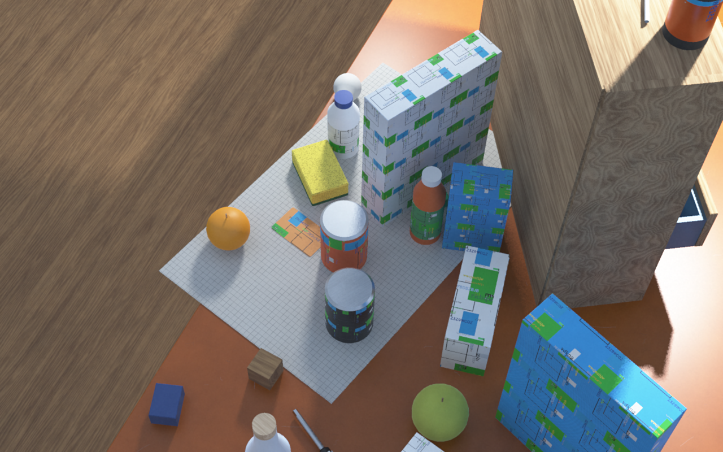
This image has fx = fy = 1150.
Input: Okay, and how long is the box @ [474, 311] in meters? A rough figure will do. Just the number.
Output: 0.2
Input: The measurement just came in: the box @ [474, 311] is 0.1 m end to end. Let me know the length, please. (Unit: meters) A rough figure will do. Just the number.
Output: 0.1
